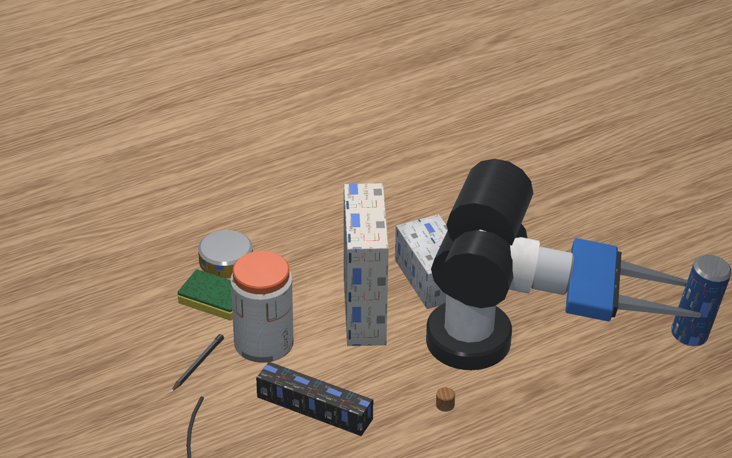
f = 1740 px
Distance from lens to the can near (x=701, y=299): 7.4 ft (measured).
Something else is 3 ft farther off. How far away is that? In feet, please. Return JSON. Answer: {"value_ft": 10.4}
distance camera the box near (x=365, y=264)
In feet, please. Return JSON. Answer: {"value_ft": 7.8}
